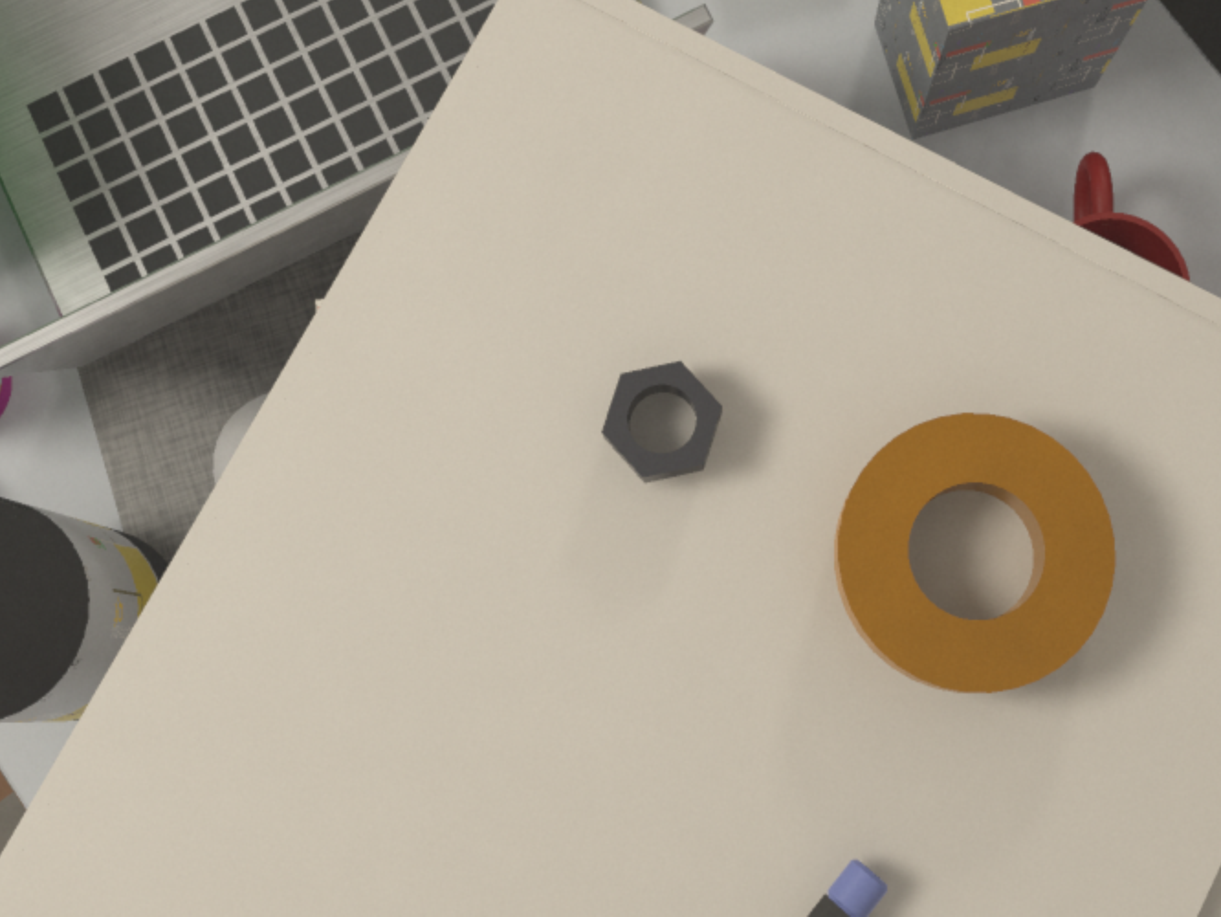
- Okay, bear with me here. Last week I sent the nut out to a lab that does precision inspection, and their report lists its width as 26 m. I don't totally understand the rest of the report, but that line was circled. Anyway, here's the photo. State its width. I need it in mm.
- About 26 mm, going by the photo. Is 26 m a typo?
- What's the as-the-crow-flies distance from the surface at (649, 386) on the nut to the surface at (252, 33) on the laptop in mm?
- My estimate is 585 mm.
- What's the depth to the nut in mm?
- Its depth is about 514 mm.
